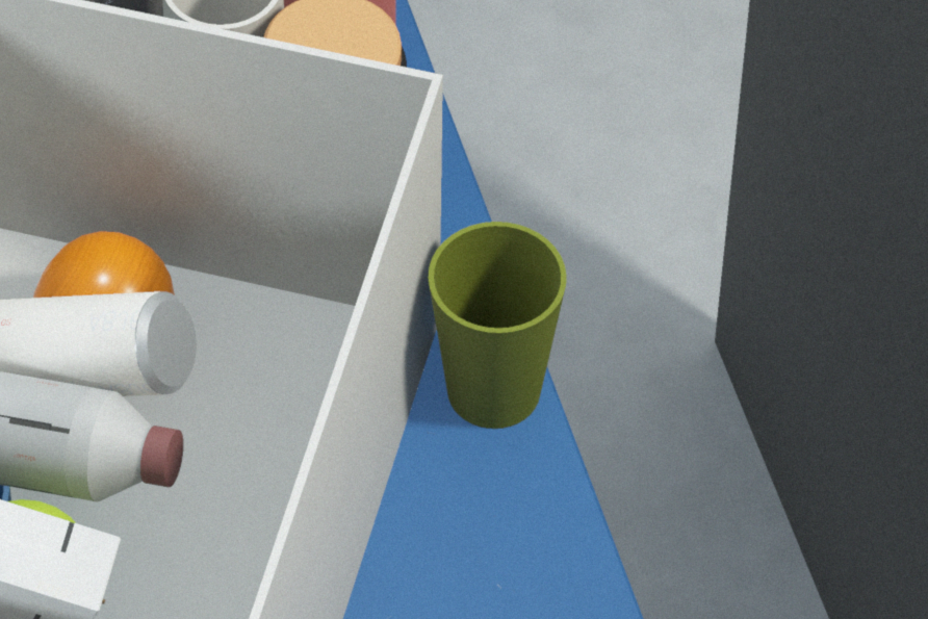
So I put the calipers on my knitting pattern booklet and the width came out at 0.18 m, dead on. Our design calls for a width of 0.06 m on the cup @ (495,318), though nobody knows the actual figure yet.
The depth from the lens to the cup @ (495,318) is 2.35 m.
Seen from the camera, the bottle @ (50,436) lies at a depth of 2.15 m.
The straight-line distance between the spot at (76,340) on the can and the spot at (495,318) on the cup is 0.28 m.
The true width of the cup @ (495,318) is 0.07 m.
